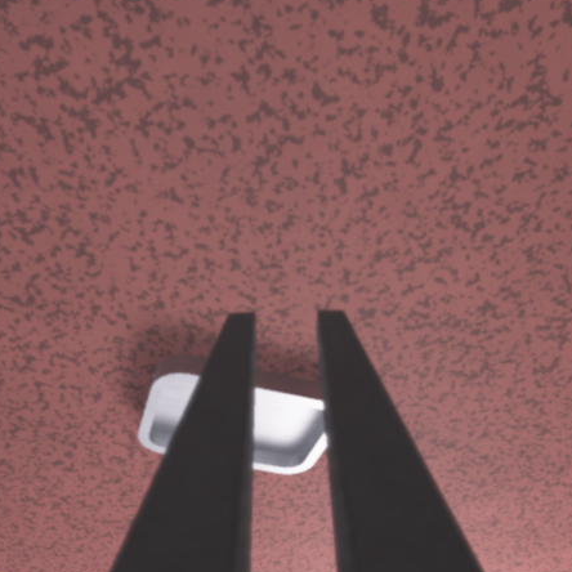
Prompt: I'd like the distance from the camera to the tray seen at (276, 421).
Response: About 231 mm.

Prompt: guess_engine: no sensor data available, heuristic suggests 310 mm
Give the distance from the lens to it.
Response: About 231 mm.

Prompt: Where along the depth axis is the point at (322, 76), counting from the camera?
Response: About 131 mm.

